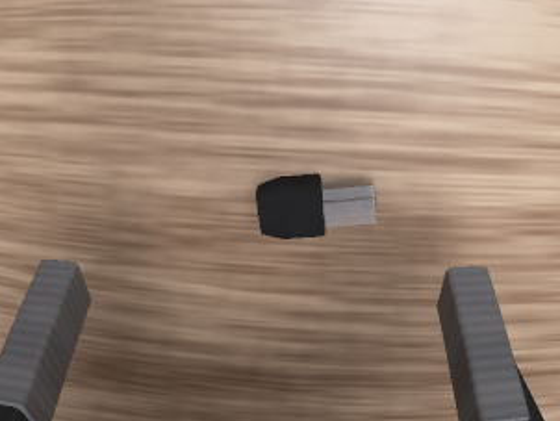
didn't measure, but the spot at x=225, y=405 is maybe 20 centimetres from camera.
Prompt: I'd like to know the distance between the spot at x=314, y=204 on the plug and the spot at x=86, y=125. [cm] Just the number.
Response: 7.4

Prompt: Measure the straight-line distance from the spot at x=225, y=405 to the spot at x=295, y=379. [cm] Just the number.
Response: 3

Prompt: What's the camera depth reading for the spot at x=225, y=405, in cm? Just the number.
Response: 20.1

